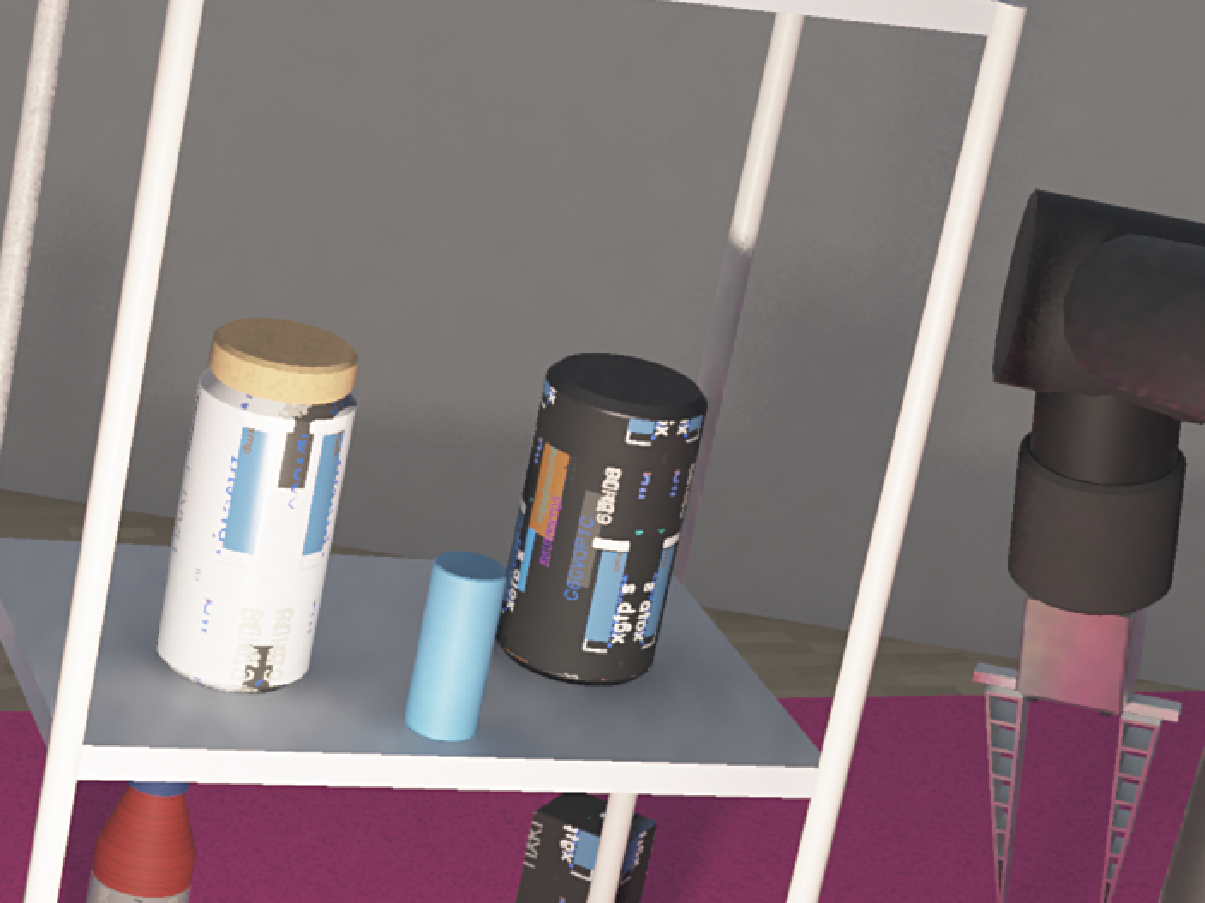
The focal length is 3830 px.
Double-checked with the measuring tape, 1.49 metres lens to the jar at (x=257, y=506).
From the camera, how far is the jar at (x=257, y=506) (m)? 1.49
